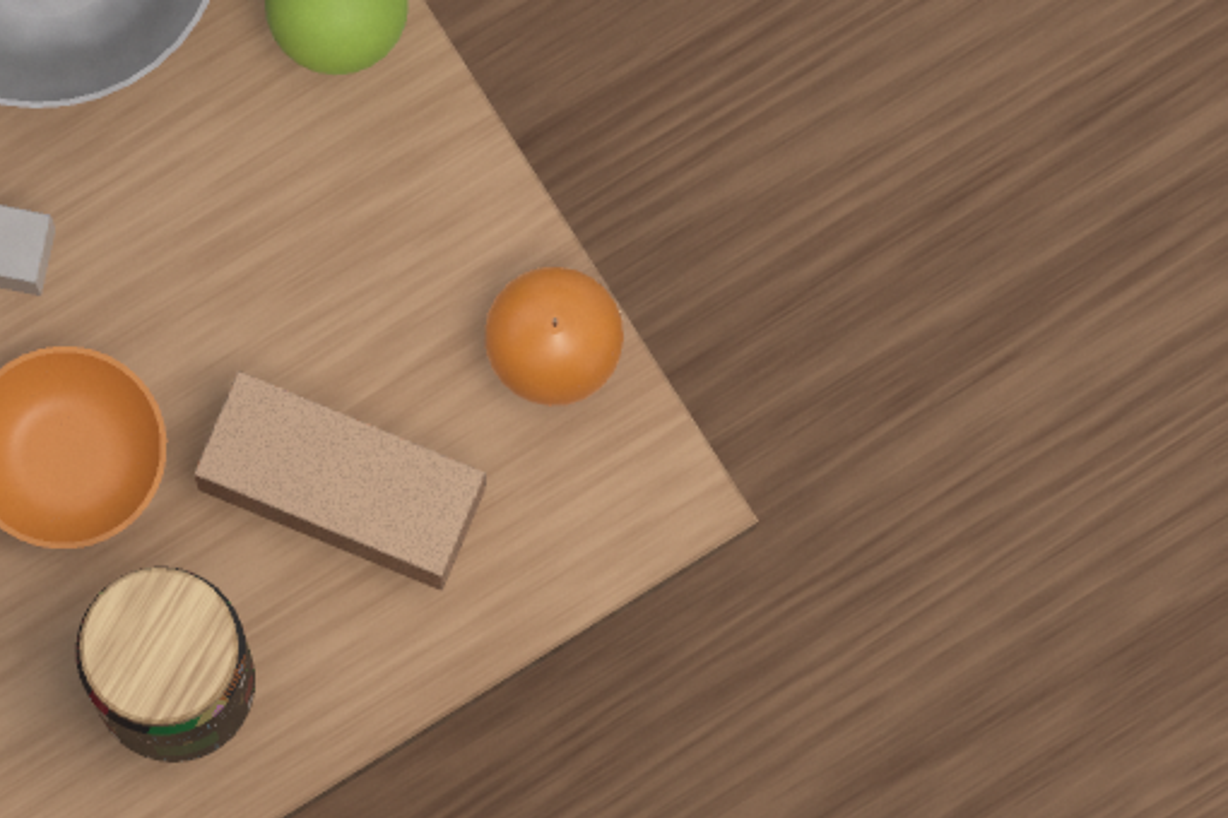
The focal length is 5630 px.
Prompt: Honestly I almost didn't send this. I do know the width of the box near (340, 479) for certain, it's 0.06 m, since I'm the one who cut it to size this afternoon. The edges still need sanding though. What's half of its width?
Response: 0.03 m

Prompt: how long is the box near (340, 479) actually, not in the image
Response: 0.13 m

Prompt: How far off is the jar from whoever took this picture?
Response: 2.64 m

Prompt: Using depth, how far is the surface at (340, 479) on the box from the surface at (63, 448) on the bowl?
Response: 0.15 m

